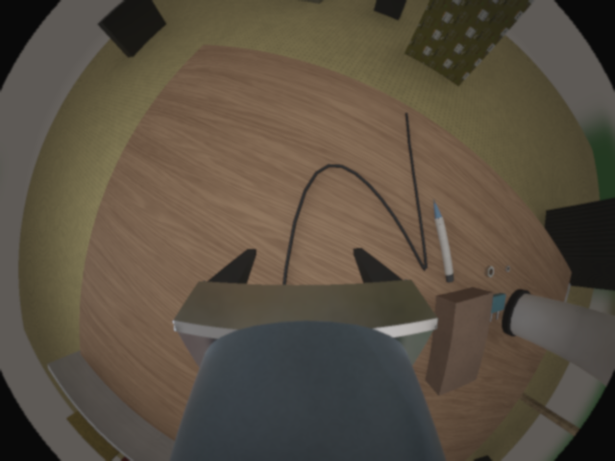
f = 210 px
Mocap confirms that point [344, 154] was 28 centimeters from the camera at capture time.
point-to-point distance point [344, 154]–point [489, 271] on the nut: 32.3 centimeters
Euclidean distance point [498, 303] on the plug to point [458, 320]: 14.1 centimeters
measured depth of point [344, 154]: 28 centimeters
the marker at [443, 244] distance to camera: 26 centimeters
